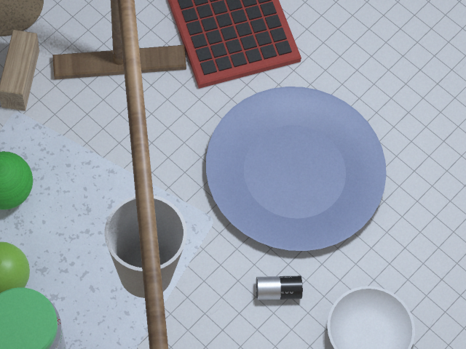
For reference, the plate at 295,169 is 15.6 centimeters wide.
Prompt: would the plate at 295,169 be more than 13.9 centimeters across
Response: yes

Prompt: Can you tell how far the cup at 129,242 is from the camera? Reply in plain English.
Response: The distance between the lens and the cup at 129,242 is 88.6 centimeters.

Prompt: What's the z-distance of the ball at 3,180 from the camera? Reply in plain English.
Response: The distance between the lens and the ball at 3,180 is 109.3 centimeters.

